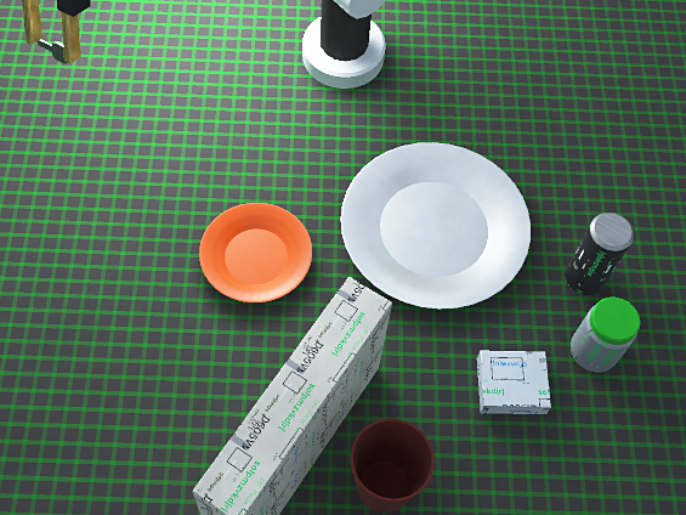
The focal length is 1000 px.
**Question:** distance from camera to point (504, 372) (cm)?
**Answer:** 123.3

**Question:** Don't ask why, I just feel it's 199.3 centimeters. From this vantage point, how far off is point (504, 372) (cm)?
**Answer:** 123.3

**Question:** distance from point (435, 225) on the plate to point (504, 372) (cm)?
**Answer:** 23.1

